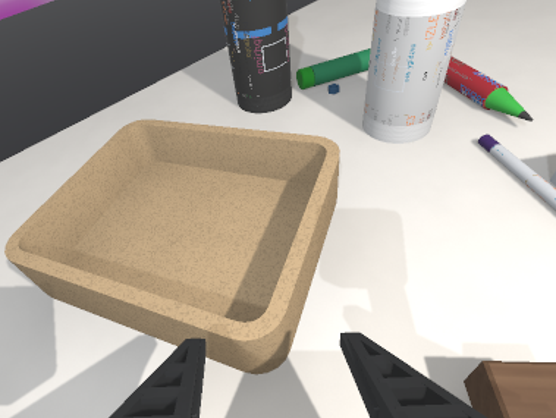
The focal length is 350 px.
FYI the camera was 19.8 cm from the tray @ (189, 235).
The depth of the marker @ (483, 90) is 25.4 cm.
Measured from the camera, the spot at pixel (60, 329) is 16.4 cm away.
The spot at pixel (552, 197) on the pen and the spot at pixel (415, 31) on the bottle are 11 cm apart.
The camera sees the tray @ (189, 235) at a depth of 19.8 cm.
